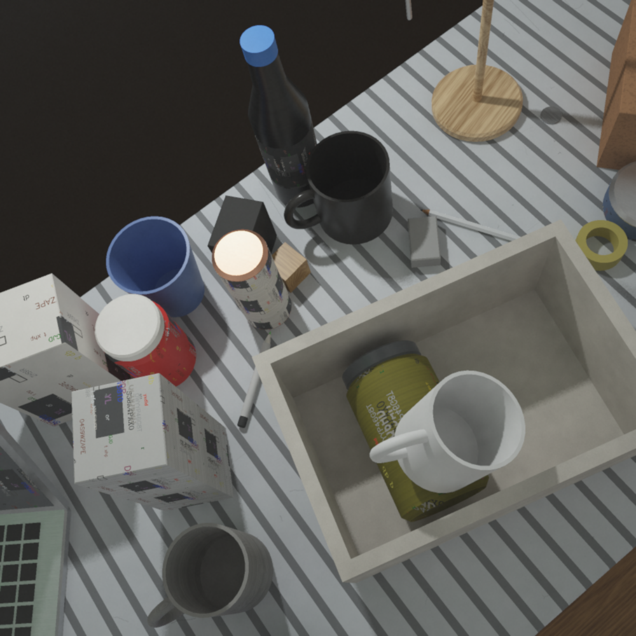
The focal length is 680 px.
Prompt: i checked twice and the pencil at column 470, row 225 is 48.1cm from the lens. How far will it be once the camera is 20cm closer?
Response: Going by the figure you gave, it's 28.1cm.

